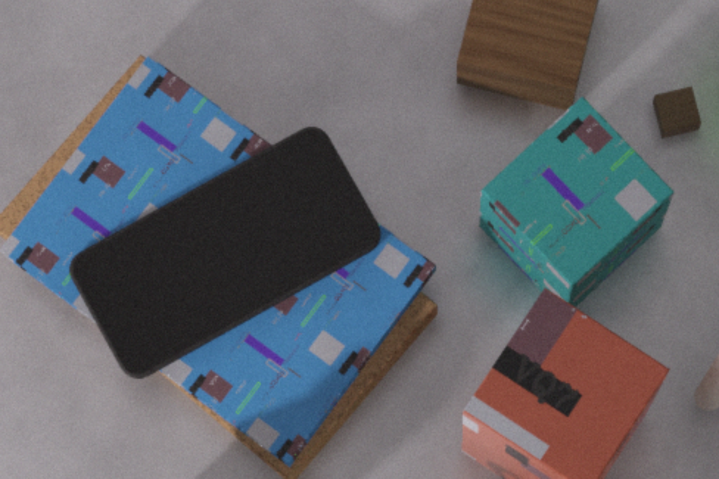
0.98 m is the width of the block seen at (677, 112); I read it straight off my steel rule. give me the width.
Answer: Roughly 0.02 m. The 0.98 m figure must have the wrong number or unit.
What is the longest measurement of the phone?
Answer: 0.15 m
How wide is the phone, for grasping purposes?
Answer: 0.07 m
